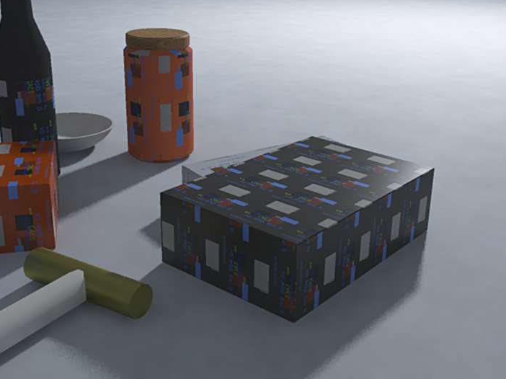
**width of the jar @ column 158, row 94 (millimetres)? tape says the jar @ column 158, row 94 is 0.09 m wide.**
90 millimeters

